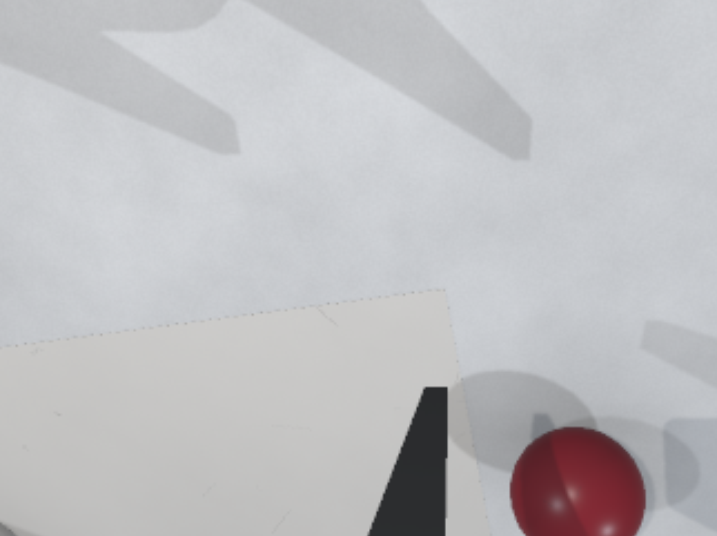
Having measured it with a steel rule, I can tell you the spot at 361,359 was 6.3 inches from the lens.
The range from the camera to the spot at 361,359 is 6.3 inches.
